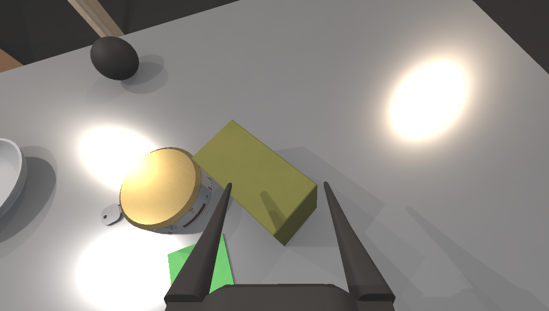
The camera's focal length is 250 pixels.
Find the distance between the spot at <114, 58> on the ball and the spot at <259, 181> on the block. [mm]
About 277 millimeters

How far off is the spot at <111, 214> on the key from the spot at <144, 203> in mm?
About 67 millimeters

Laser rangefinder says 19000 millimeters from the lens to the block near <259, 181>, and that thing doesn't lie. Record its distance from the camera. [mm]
19000 millimeters can't be right. It looks like about 187 millimeters.

